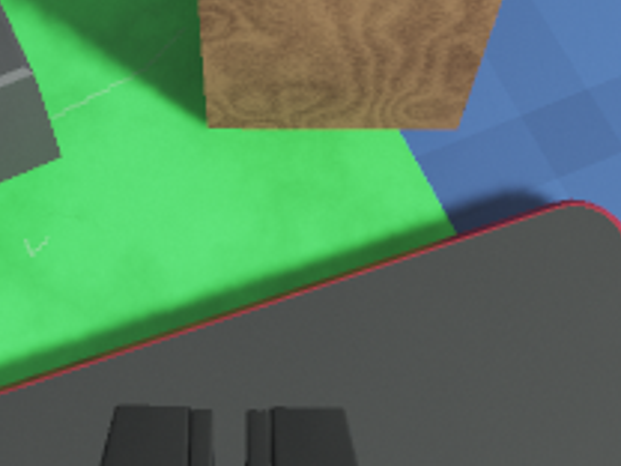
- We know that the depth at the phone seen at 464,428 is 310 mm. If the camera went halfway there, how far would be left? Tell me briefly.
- Going by the figure you gave, it's 155 mm.
